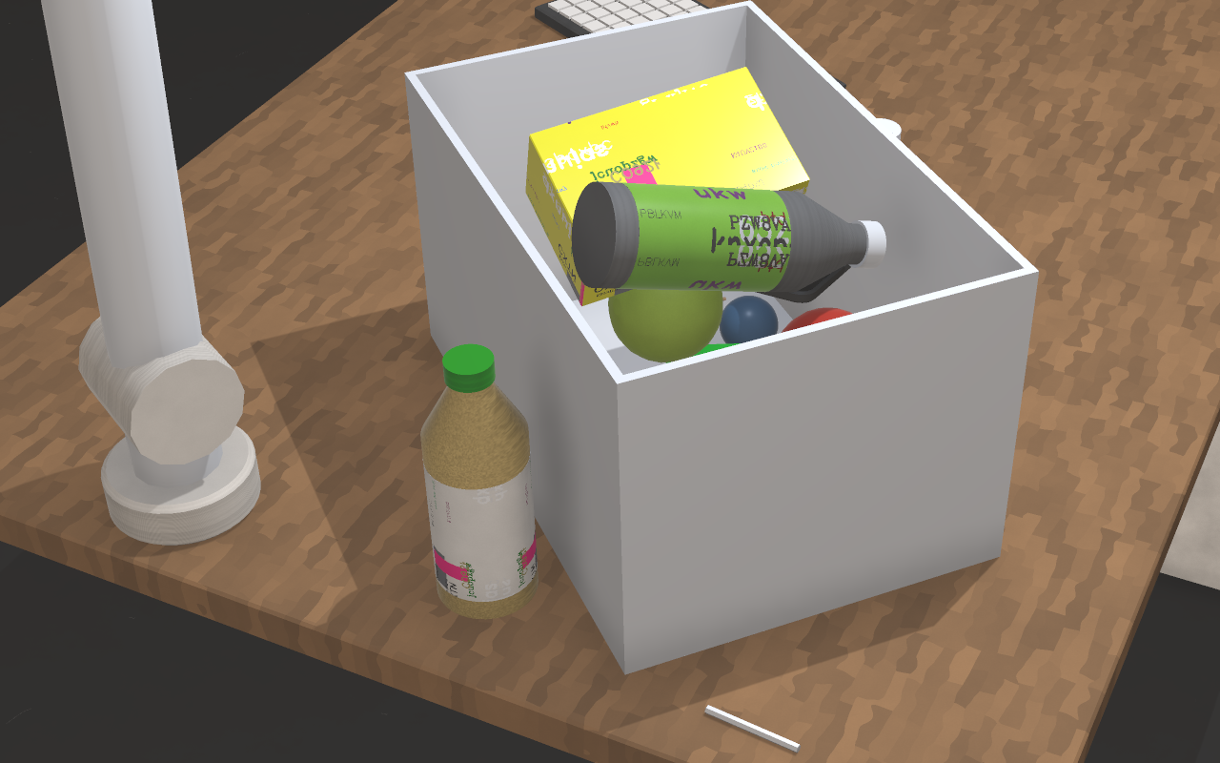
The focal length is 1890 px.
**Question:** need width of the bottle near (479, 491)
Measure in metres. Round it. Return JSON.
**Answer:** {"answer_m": 0.06}

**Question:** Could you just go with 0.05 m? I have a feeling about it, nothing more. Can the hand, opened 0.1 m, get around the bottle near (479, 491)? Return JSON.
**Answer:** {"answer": true}

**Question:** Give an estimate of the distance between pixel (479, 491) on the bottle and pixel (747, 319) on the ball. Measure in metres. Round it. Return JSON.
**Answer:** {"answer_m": 0.32}

